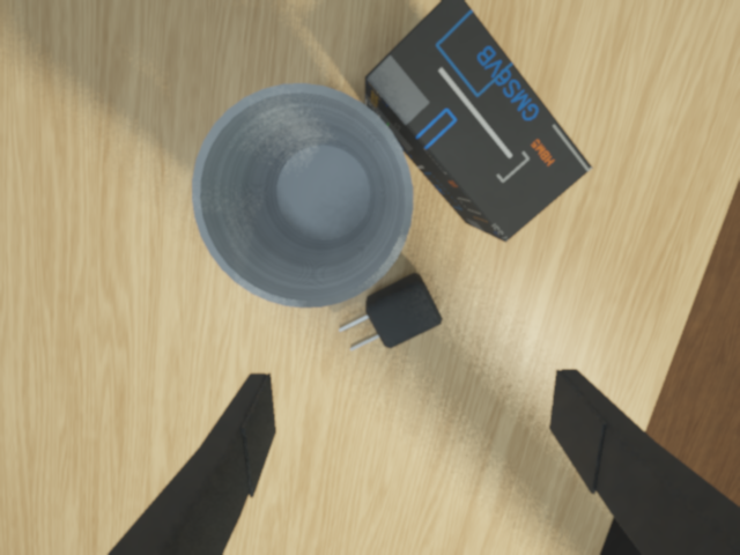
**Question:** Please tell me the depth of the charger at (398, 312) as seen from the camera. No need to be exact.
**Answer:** about 0.21 m

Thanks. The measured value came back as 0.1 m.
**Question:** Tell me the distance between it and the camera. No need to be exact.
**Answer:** 0.1 m

